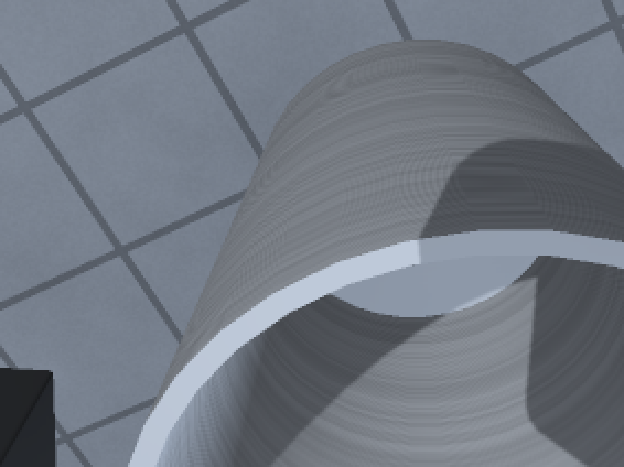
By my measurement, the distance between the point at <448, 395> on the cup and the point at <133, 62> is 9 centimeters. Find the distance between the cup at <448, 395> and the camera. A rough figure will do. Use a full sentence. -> Relative to the camera, the cup at <448, 395> sits at a depth of 22 centimeters.
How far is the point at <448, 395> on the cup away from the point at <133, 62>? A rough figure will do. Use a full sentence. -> The vector from the point at <448, 395> on the cup to the point at <133, 62> has a length of 9 centimeters.
